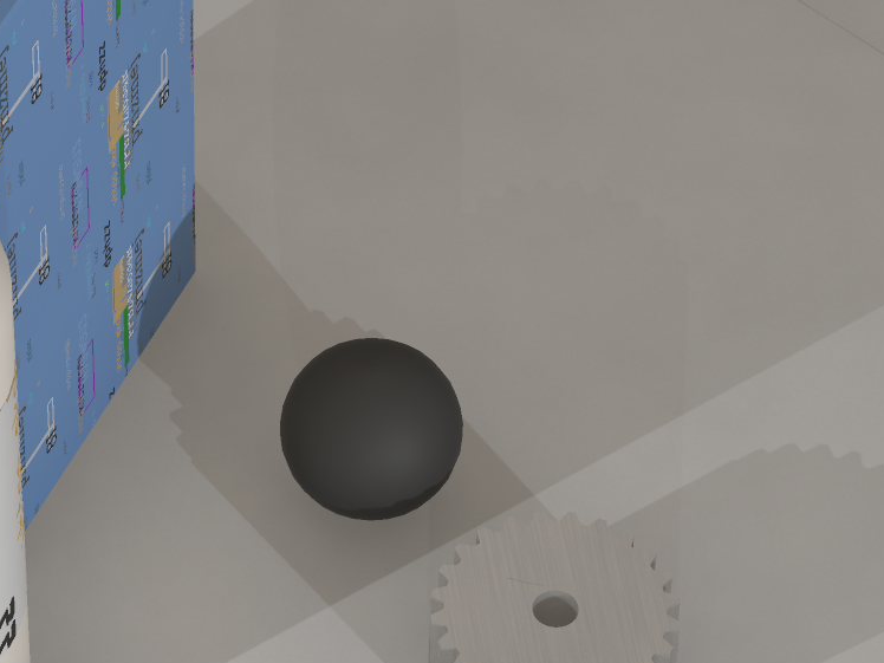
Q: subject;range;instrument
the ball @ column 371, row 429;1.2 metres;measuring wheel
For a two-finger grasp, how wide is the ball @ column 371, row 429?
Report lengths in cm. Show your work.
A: Depth ≈ 120.0 cm (given)
Opposite edges: (307, 492), (435, 365)
Size in the image = √((435 − 307)² + (492 − 365)²) = 180 px
Focal length ≈ 5640 px
Real size = depth × size in the image ÷ focal length = 120.0 × 180 ÷ 5640 = 3.8 cm
